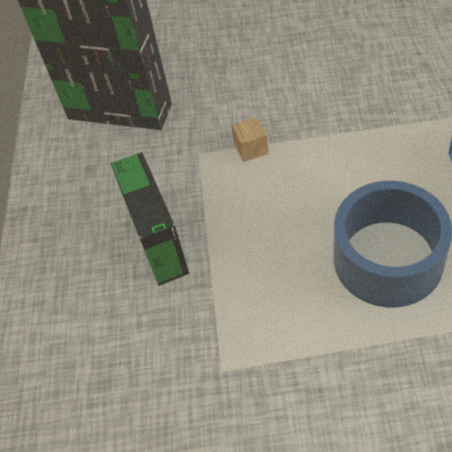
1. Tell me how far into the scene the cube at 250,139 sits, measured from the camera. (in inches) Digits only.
25.3
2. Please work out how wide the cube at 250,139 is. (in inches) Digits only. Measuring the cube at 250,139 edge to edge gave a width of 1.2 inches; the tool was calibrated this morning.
1.2
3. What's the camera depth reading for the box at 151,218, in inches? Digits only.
21.8
